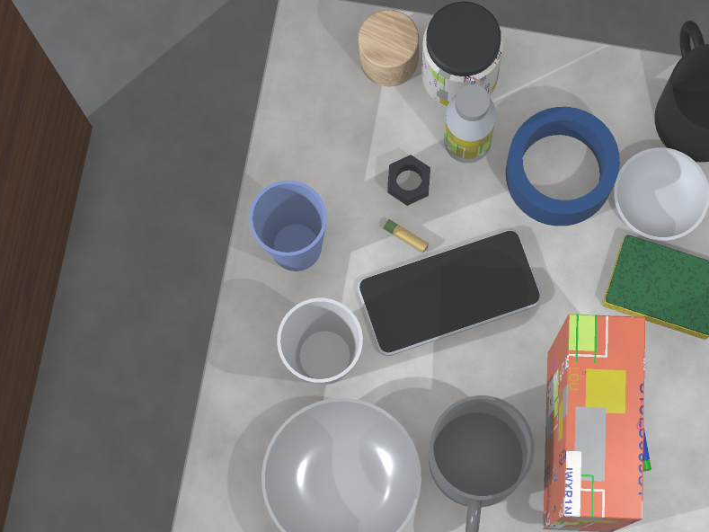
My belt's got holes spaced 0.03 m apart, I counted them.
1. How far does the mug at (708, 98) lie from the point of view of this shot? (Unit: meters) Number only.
1.57
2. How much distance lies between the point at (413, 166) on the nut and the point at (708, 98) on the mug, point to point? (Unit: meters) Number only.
0.29
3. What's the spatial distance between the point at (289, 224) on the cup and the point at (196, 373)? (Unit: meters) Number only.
0.71
